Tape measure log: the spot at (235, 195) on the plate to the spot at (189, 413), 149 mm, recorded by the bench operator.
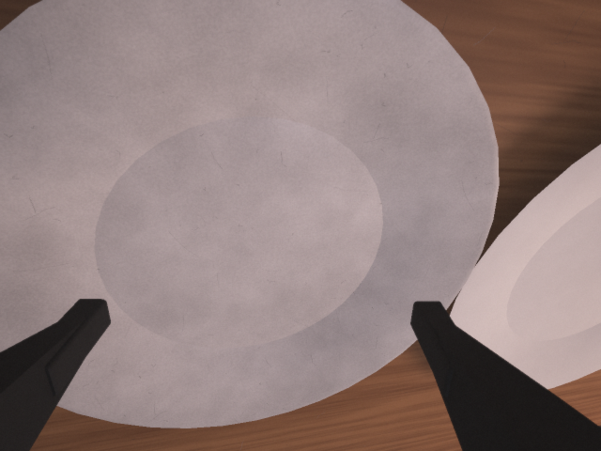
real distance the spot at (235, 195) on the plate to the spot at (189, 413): 149 mm
